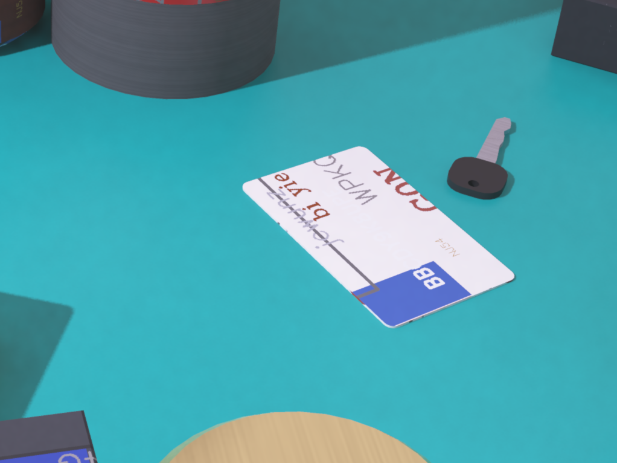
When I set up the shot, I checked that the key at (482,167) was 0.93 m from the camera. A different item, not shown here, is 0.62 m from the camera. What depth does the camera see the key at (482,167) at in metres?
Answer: 0.93m
